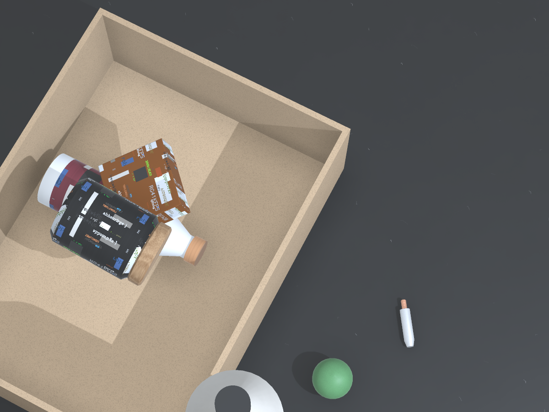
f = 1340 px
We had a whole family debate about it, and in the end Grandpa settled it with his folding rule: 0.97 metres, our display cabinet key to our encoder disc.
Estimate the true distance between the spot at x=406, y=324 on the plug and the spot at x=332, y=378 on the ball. About 0.11 metres
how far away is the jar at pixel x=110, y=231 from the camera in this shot About 1.32 metres
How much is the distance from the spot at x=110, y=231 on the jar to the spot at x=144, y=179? About 0.1 metres
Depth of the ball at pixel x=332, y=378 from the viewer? About 1.39 metres
